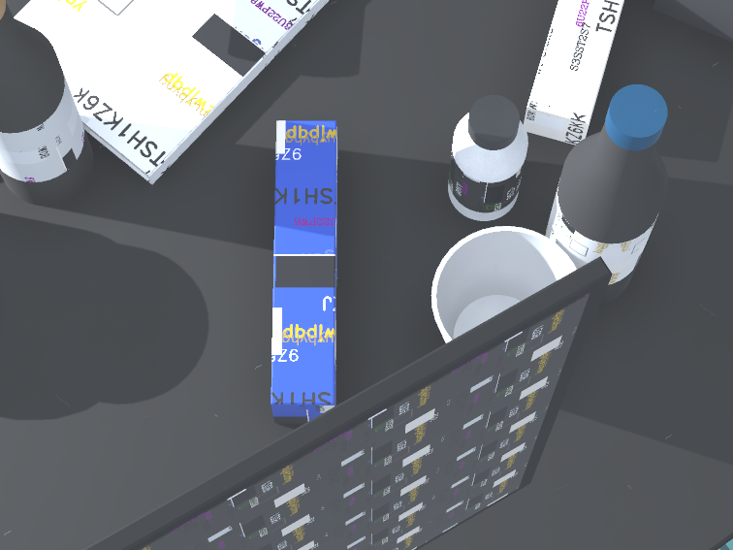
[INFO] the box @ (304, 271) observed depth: 107 centimeters
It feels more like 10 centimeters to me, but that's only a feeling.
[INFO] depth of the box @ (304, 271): 107 centimeters
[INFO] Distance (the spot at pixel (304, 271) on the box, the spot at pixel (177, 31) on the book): 20 centimeters
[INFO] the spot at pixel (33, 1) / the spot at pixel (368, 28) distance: 22 centimeters
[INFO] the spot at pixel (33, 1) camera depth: 117 centimeters
